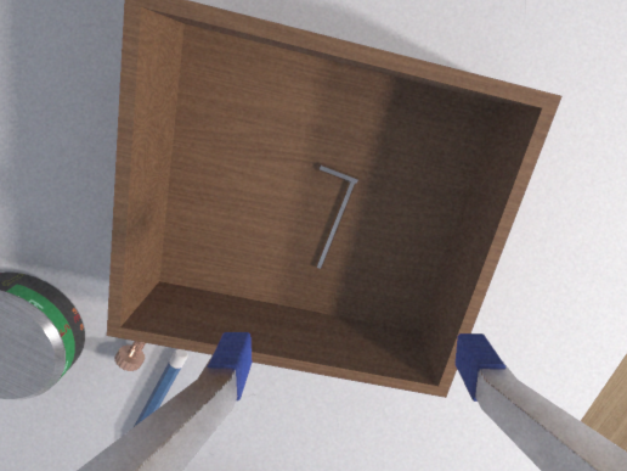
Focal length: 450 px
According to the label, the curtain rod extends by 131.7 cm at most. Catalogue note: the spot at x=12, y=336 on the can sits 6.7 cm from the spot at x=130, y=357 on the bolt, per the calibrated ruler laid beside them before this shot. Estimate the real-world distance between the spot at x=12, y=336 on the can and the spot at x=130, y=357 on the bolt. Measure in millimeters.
67

